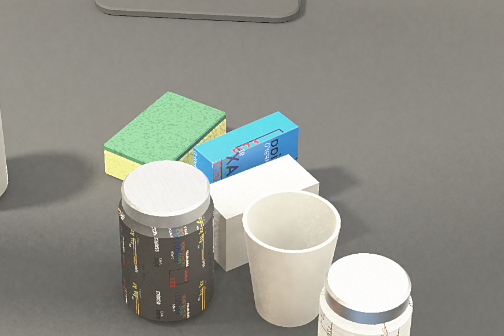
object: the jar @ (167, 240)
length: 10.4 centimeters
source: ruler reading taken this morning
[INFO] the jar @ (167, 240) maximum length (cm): 10.4
